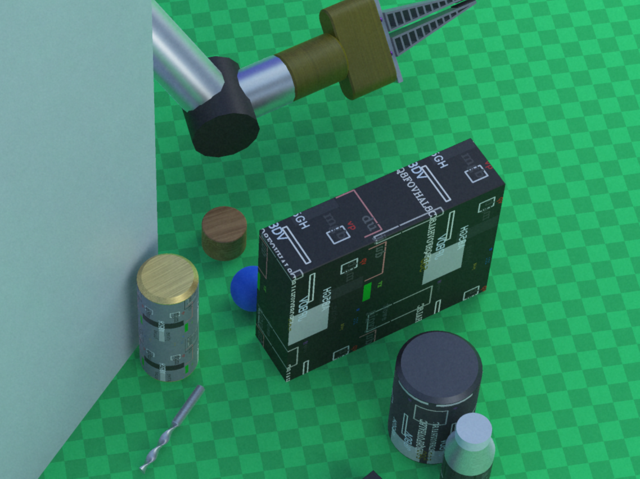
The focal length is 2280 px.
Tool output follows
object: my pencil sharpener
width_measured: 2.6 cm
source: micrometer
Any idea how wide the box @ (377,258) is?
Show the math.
Distance ~ 200.9 cm
Edges: (256, 313), (502, 200)
Size in the image = sqrt((502 - 256)**2 + (313 - 200)**2) = 271 px
Real size = distance * size in the image / focal length = 200.9 * 271 / 2280 = 23.9 cm
